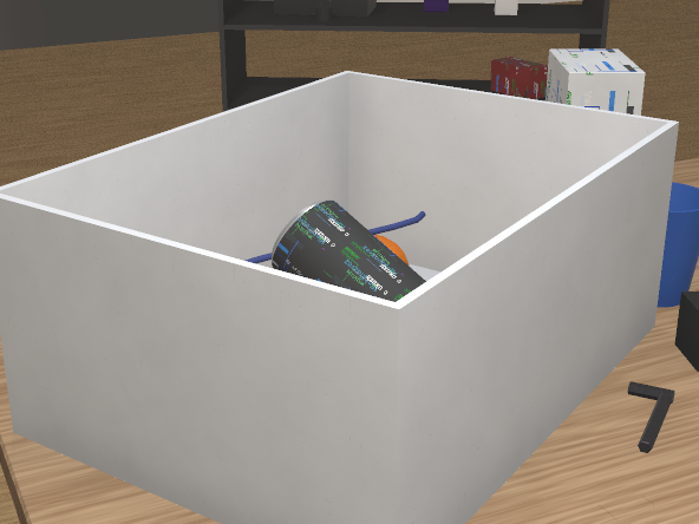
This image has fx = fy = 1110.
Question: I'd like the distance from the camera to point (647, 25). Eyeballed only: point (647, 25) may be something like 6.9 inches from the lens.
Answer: 222.1 inches

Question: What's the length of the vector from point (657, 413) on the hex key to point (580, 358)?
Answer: 2.5 inches

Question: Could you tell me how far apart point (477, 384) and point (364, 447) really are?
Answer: 3.5 inches

